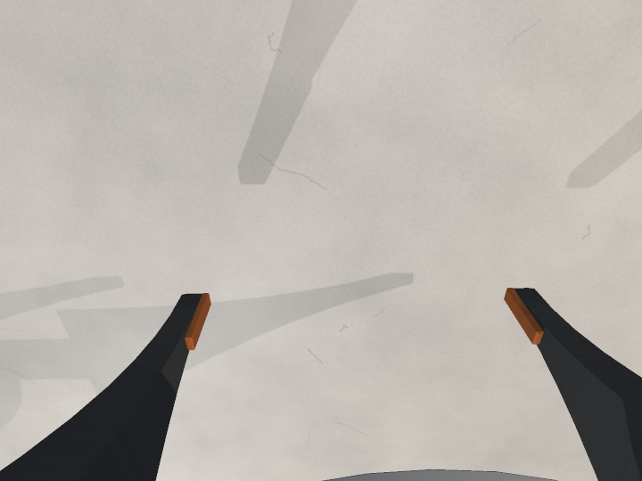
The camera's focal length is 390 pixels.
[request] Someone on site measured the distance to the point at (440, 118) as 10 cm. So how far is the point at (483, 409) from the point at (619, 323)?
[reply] 5.7 cm
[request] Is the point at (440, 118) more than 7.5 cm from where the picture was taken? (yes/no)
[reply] Yes
